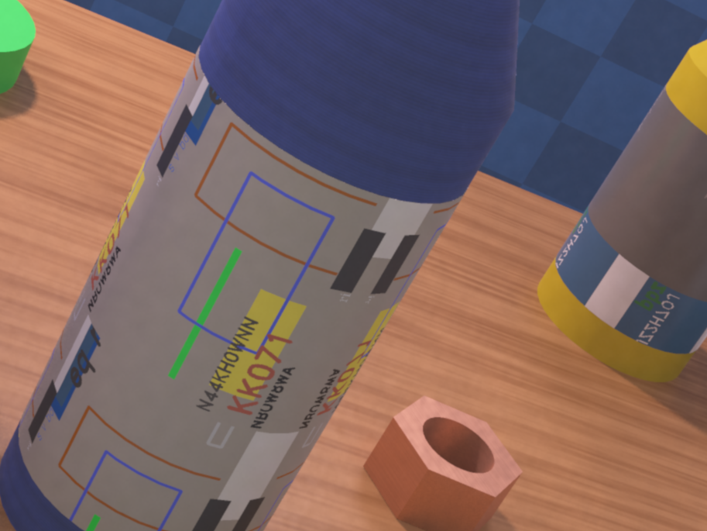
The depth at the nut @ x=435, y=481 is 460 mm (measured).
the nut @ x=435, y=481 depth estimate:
460 mm
